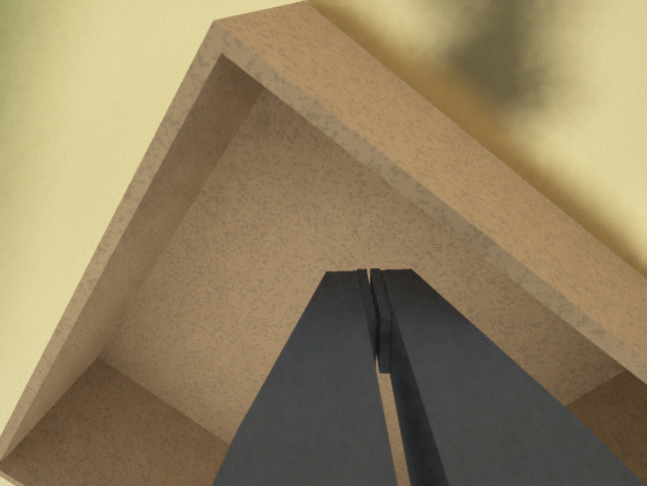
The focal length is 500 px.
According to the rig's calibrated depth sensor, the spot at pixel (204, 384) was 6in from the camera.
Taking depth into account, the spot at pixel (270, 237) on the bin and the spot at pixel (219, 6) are 2in apart.
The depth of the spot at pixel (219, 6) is 4in.
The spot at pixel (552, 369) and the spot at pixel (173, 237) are 4in apart.
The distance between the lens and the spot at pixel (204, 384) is 6in.
